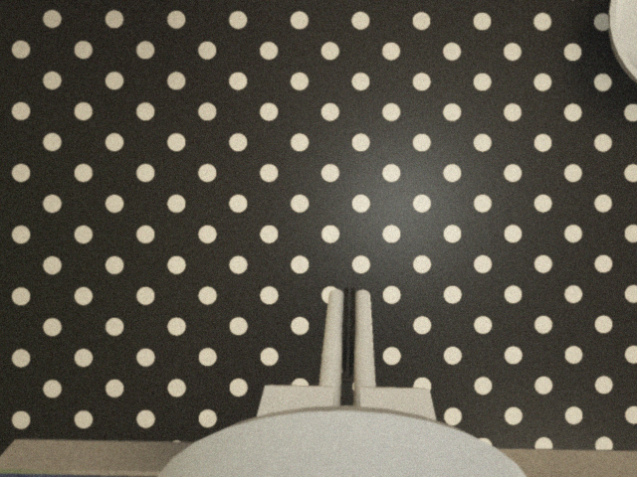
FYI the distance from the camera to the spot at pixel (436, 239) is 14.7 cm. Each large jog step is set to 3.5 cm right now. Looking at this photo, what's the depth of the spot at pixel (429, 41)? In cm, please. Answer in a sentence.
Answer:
That's 14.7 cm.
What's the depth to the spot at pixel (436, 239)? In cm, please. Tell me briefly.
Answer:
14.7 cm.
